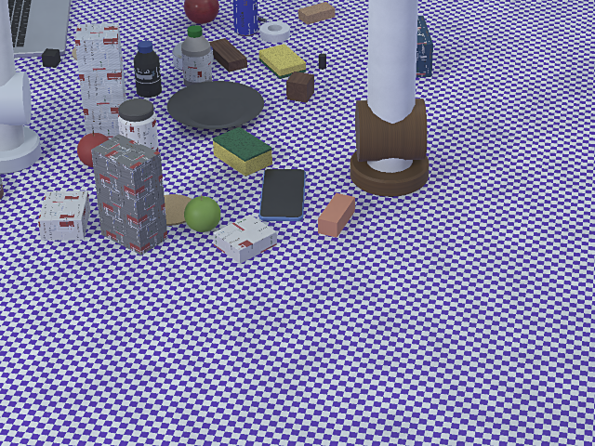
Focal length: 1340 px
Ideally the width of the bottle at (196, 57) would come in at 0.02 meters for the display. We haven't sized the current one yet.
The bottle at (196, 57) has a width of 0.06 meters.
